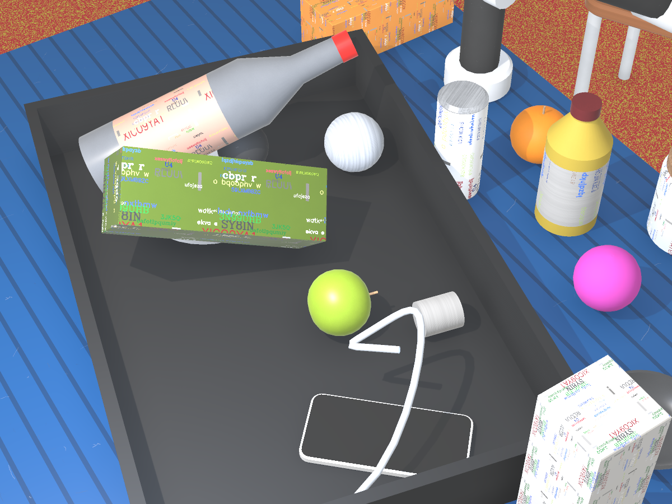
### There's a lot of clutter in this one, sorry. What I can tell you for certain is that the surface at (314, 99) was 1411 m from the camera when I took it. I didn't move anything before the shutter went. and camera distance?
I think there's been a mix-up: it looks like 1411 millimeters, not 1411 m.

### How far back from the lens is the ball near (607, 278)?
1139 millimeters.

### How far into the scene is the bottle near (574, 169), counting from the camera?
1187 millimeters.

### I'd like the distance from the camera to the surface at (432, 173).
1235 millimeters.

